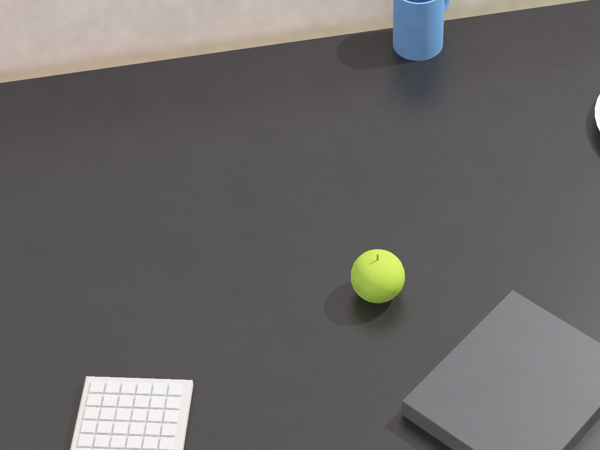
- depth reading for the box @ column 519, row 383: 1.64 meters.
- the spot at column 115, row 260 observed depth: 1.83 meters.
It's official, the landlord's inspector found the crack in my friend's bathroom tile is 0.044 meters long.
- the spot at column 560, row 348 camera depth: 1.67 meters.
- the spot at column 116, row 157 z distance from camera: 1.96 meters.
